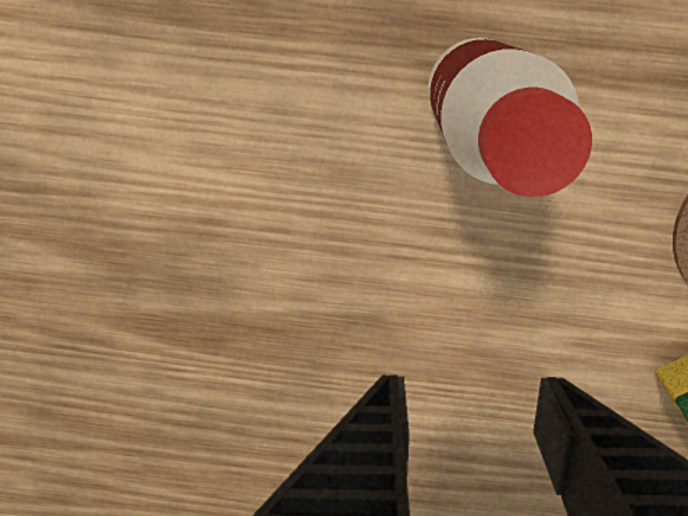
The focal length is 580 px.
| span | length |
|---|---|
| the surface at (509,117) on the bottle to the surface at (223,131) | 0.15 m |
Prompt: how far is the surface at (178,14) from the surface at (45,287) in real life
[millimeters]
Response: 150 mm

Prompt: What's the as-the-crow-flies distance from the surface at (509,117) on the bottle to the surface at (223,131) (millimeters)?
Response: 150 mm

